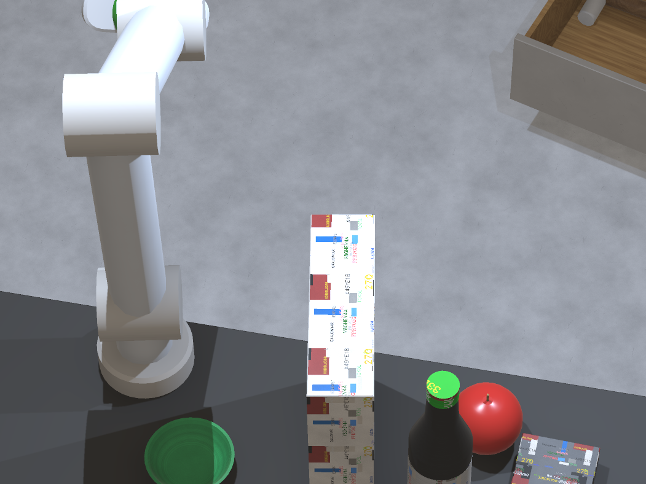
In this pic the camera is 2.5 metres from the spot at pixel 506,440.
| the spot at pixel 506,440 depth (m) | 2.5 |
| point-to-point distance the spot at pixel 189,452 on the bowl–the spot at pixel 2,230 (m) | 1.3 |
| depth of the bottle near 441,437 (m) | 2.3 |
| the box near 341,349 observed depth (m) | 2.3 |
